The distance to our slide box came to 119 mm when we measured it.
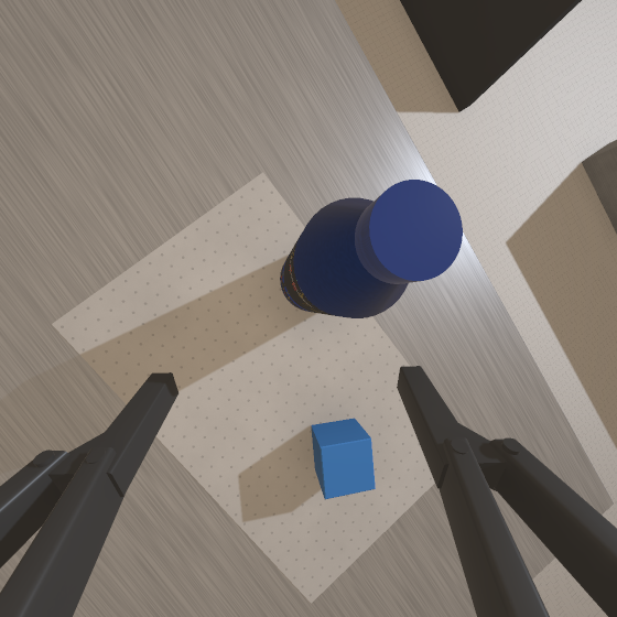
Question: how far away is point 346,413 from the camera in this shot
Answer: 262 mm

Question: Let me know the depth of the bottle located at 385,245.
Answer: 83 mm

